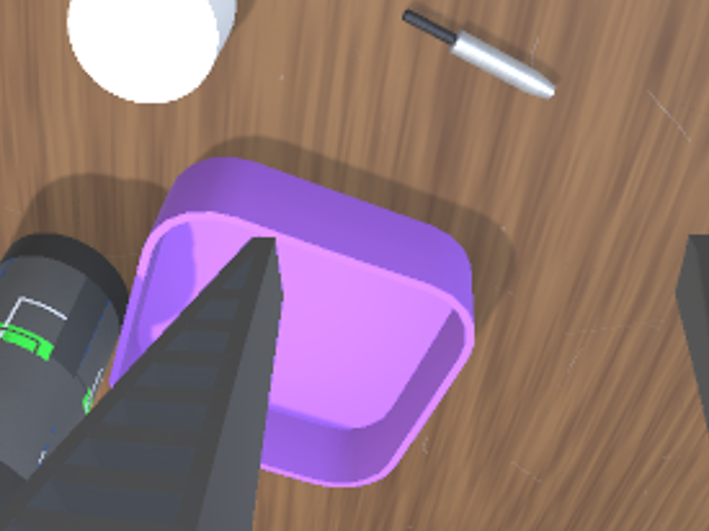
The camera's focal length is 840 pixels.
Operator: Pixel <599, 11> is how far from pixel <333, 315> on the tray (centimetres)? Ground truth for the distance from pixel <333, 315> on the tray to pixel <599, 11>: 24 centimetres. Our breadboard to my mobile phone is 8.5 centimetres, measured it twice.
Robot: 24 centimetres
